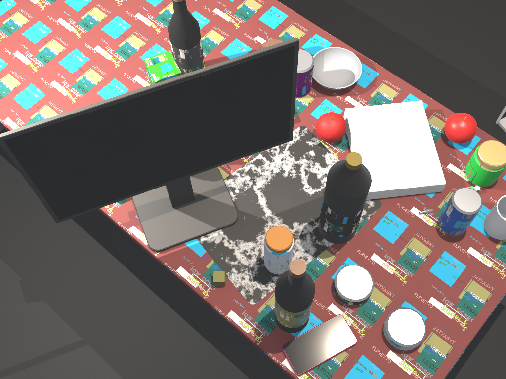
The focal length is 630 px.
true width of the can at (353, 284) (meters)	0.09
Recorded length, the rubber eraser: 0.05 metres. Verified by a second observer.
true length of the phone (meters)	0.15
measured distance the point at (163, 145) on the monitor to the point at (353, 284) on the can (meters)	0.51
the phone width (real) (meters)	0.07
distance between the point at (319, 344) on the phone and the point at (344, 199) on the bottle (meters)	0.32
